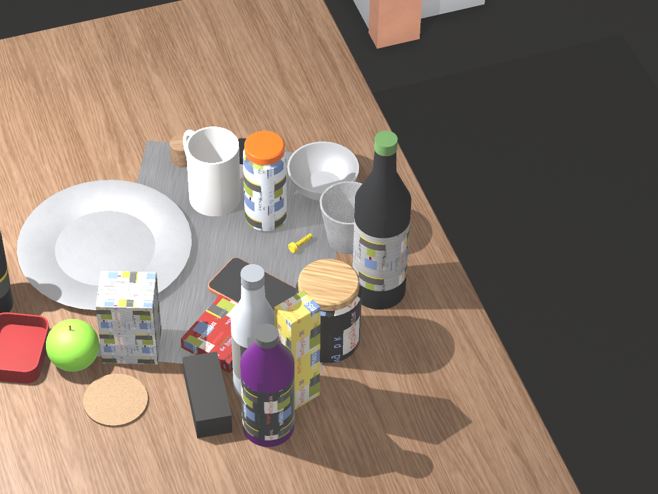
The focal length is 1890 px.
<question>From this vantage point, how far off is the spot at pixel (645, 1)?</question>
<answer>4.43 m</answer>
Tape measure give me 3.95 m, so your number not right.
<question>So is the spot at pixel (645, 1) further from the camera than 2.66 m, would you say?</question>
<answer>Yes</answer>
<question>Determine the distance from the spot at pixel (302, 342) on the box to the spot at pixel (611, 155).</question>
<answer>1.61 m</answer>
